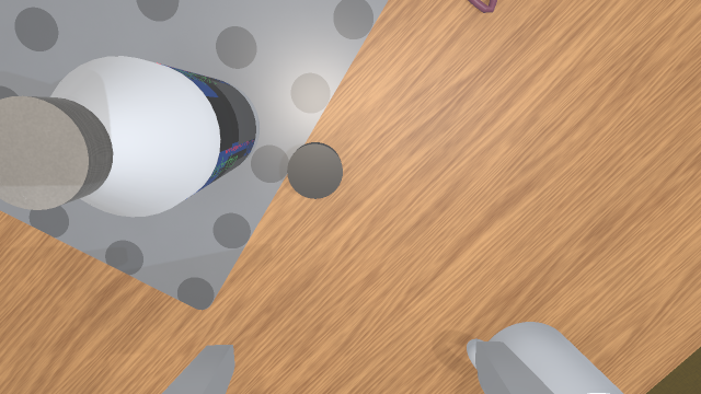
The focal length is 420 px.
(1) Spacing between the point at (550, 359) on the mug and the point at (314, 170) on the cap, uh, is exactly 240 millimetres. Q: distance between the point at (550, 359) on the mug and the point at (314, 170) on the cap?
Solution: 240 millimetres
